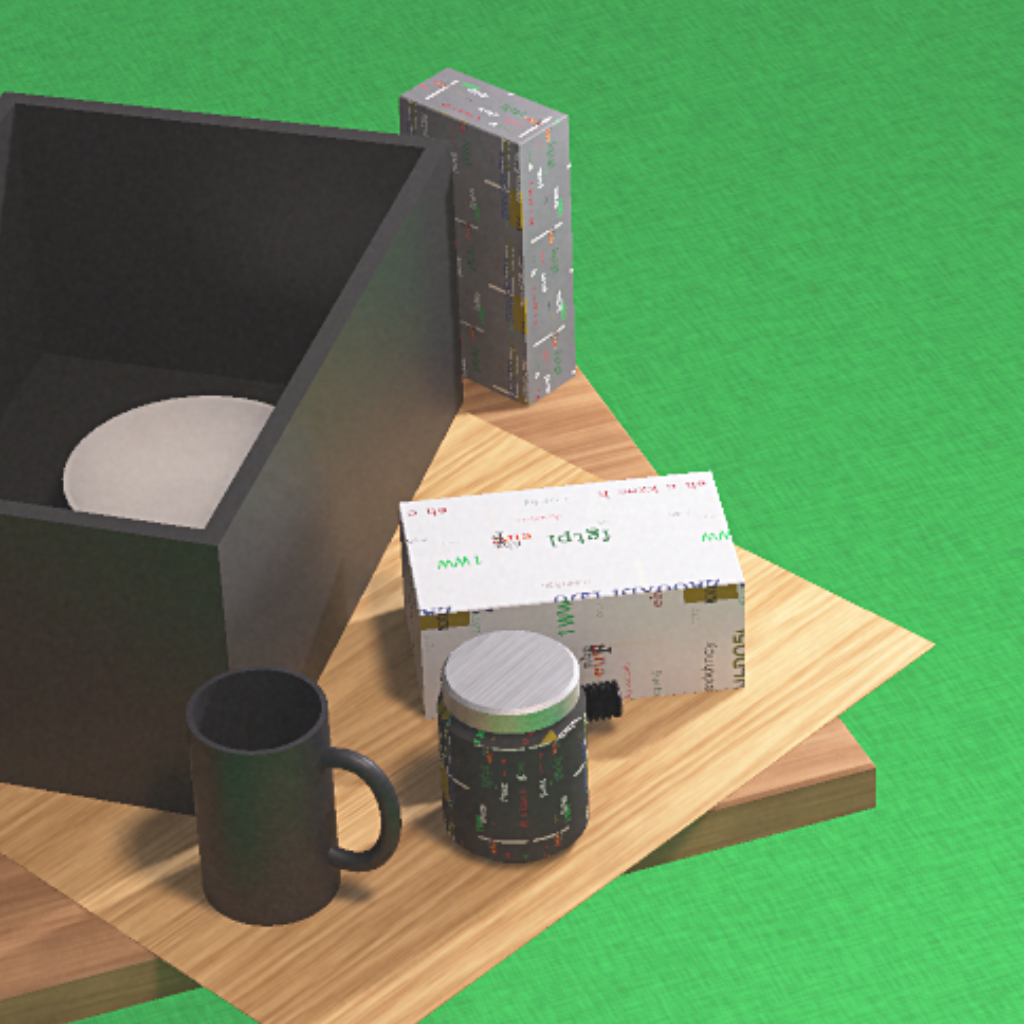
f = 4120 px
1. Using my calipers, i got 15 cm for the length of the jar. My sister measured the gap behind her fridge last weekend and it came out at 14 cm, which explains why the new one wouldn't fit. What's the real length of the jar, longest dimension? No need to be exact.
15 cm.
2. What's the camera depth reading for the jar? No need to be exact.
Approx. 263 cm.
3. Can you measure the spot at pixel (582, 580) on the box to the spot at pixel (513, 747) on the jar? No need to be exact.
Approx. 20 cm.
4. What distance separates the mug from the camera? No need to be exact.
Approx. 261 cm.
